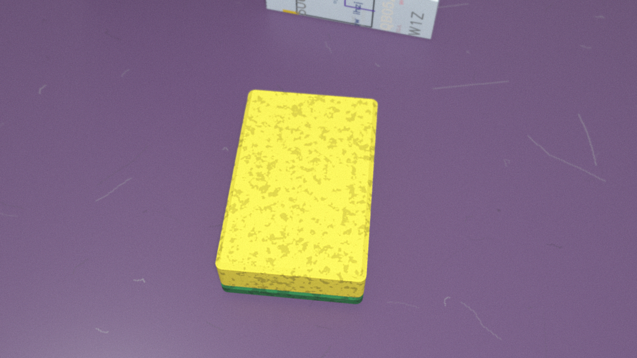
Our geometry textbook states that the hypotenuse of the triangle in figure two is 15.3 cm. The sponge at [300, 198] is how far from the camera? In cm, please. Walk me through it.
Physical span ~ 5.7 cm
Edges: (230, 189), (371, 202)
Span in pixels = sqrt((371 - 230)**2 + (202 - 189)**2) = 142 px
Focal length ~ 690 px
Distance from the camera = focal length * physical span / span in pixels = 690 * 5.7 / 142 = 27.7 cm
